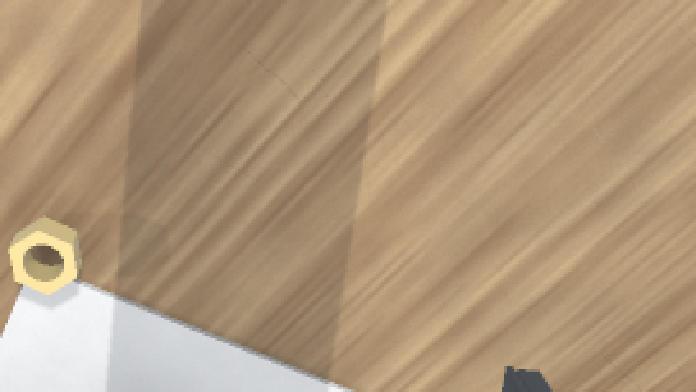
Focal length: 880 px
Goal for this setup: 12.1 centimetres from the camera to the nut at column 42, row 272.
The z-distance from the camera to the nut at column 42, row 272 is 26.2 centimetres.
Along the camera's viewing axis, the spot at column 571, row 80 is 26.9 centimetres out.
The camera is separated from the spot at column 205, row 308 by 28.3 centimetres.
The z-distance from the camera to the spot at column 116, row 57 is 24.7 centimetres.
